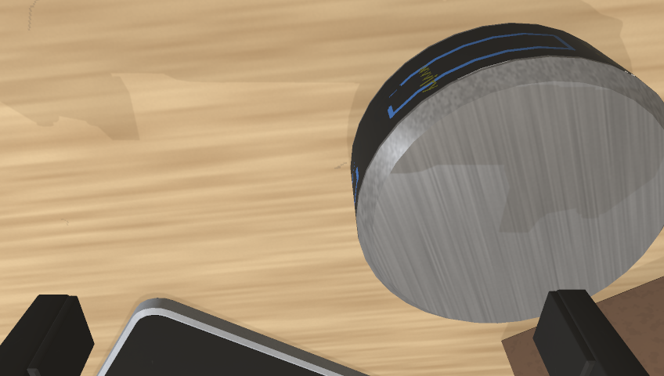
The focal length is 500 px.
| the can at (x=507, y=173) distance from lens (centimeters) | 12.2 |
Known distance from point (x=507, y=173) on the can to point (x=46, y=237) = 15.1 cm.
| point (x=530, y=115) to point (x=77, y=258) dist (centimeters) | 15.6 |
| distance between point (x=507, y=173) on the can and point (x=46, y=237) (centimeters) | 15.1 |
